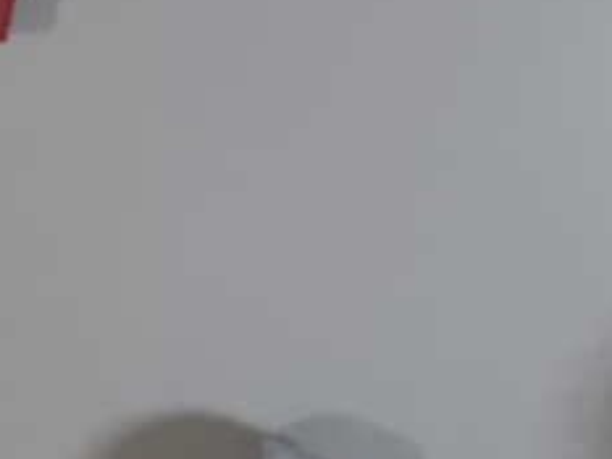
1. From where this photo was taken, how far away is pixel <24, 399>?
Estimated at 22 cm.
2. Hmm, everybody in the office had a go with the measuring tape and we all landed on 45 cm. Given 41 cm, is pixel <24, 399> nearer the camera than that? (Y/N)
N
